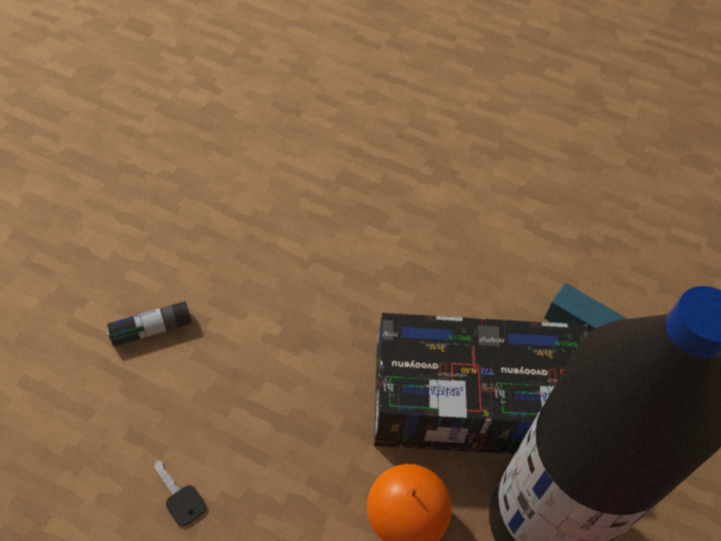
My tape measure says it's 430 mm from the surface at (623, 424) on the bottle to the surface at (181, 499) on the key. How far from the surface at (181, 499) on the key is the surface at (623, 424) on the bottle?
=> 430 mm
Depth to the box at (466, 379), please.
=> 743 mm
